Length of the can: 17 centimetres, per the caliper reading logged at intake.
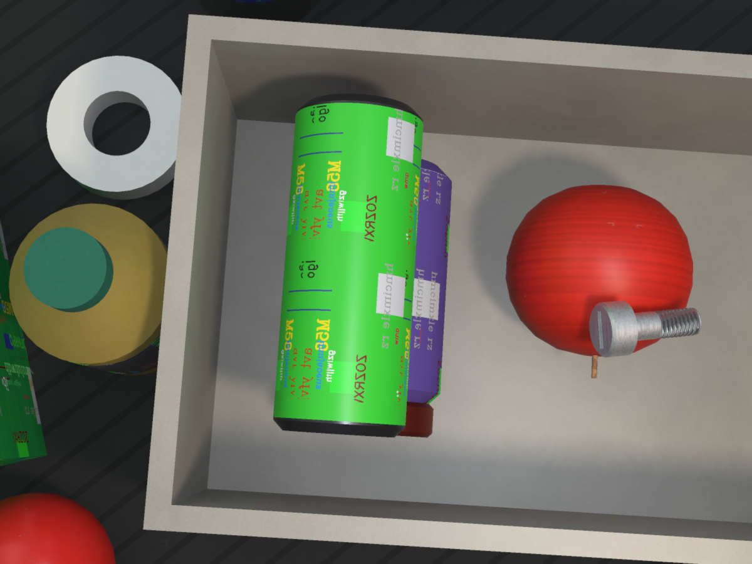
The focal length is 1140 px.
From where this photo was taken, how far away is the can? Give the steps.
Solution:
True span = 17.0 cm (given)
Endpoints: (338, 433), (360, 94)
Span in the image = sqrt((360 - 338)**2 + (433 - 94)**2) = 340 px
Depth = focal length * true span / span in the image = 1140 * 17.0 / 340 = 57.0 cm
